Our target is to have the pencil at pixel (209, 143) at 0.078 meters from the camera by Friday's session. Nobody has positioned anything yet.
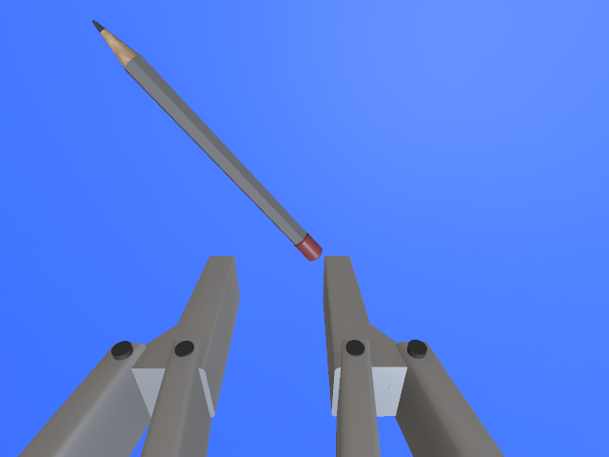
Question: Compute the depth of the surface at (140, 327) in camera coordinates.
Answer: 0.226 meters

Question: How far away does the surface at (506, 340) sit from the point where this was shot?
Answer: 0.229 meters

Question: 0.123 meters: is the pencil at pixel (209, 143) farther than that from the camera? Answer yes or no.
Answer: yes

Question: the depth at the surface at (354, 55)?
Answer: 0.147 meters

